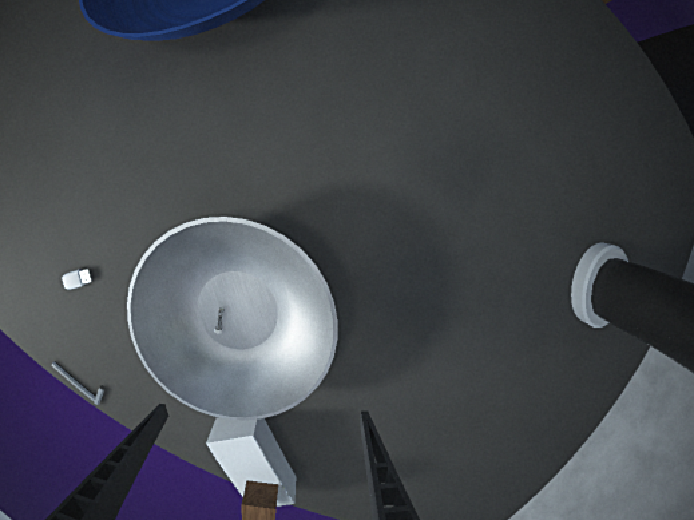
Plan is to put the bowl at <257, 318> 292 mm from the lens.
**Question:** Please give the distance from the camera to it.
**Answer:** 251 mm, roughly.

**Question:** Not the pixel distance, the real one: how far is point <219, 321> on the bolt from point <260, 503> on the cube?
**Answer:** Estimated: 167 mm.

